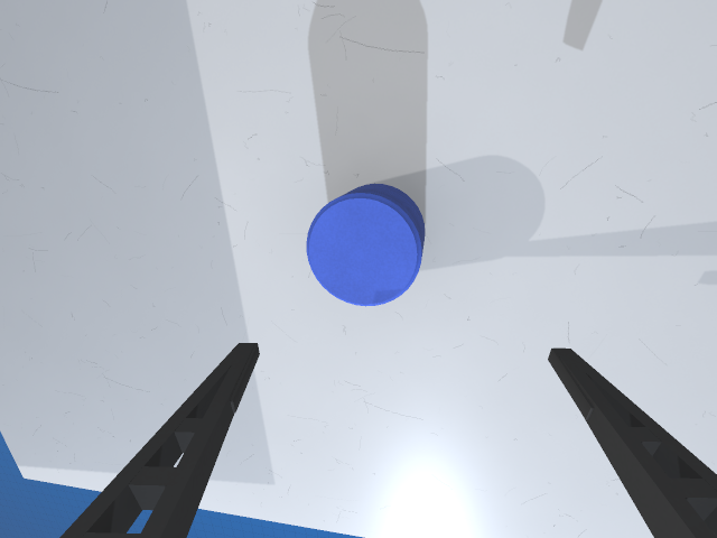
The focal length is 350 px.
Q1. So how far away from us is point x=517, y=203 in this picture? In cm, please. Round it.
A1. ~12 cm

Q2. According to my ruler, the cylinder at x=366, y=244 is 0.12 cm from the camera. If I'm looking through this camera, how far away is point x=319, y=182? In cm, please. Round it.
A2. ~14 cm

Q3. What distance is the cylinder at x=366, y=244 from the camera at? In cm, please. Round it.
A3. That 0.12 cm doesn't fit this picture. I'd estimate 11 cm.

